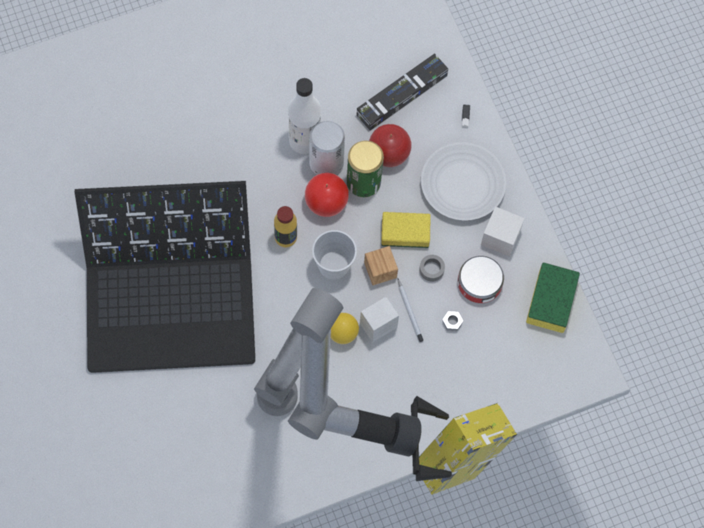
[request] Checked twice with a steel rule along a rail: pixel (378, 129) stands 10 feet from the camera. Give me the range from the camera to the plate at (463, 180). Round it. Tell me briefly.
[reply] It's 10 feet away.
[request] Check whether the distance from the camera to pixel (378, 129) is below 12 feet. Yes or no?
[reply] Yes.
